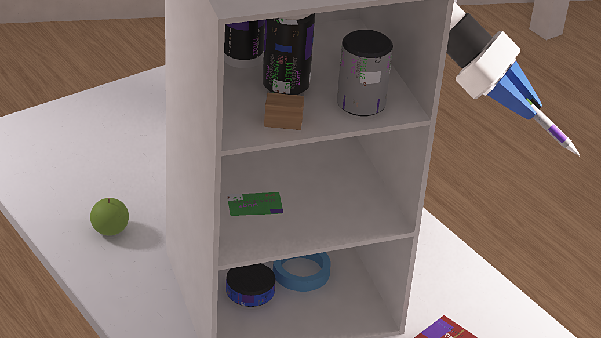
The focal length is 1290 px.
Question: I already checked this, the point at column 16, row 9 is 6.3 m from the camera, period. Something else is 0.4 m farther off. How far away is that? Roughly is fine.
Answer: 6.7 m

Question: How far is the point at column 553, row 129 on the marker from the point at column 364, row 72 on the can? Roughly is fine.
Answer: approx. 0.7 m

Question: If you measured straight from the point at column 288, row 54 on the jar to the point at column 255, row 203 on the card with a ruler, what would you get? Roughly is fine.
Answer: approx. 0.4 m

